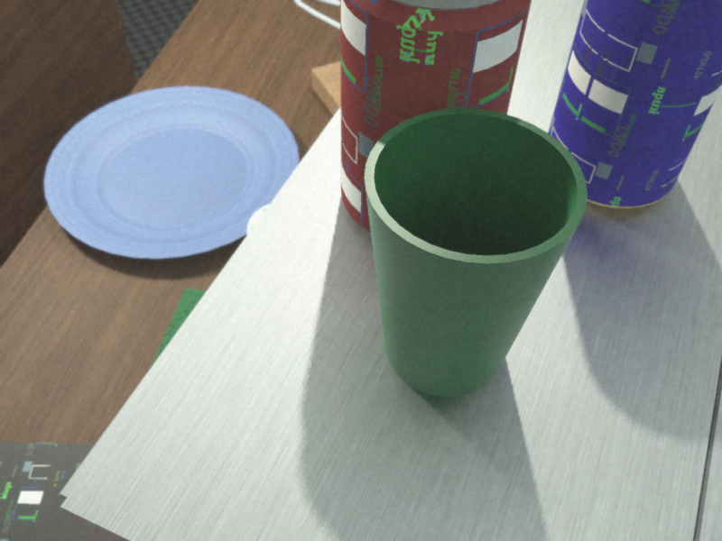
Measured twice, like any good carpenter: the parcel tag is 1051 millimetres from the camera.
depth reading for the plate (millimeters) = 795
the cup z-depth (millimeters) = 286
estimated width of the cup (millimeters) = 65
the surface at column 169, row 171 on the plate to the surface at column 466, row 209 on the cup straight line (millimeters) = 570
